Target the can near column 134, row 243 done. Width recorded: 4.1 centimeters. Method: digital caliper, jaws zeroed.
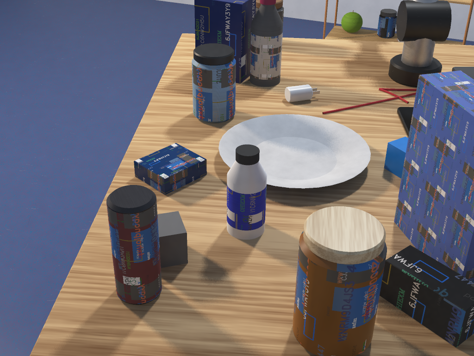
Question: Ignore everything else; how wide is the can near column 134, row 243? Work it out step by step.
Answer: True span ~ 4.1 cm (as stated)
No estimate is needed, so the answer is 4.1 cm.
